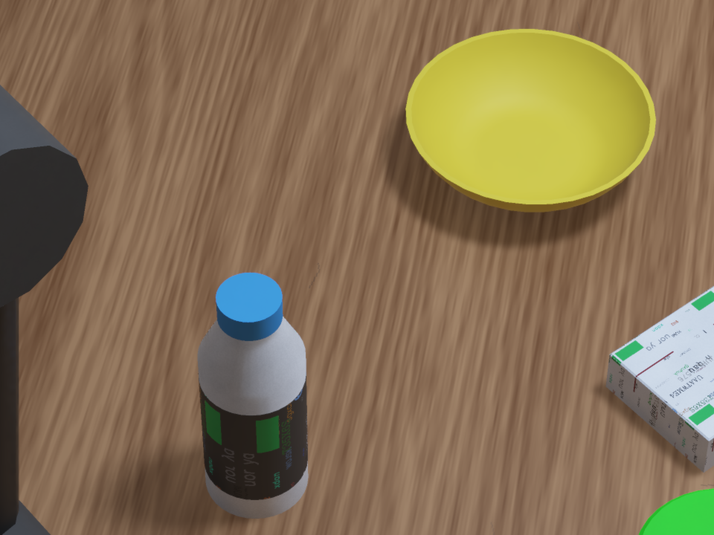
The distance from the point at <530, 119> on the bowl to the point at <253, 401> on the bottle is 0.32 m.
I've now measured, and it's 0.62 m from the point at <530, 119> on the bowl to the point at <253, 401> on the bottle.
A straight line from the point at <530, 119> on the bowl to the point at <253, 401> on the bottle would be 0.62 m long.
